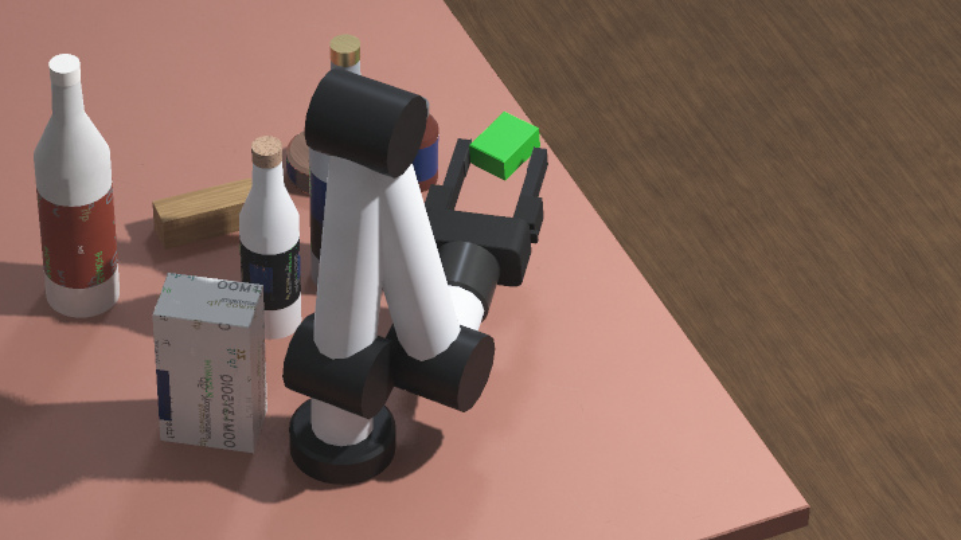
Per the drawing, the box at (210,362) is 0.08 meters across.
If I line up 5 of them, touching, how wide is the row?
0.4 meters

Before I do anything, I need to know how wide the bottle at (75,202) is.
0.06 meters

